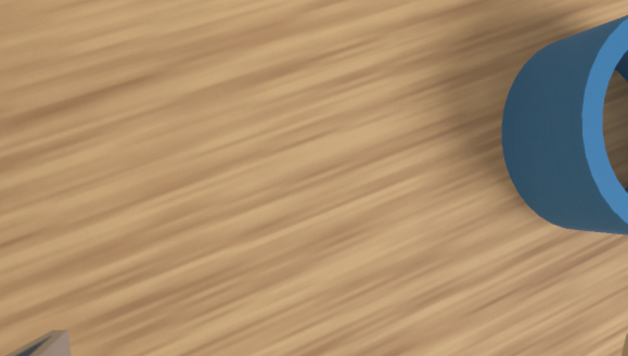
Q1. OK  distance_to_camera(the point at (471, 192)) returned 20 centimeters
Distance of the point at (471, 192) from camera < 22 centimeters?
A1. Yep.

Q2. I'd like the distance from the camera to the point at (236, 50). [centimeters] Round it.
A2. It's 17 centimeters away.

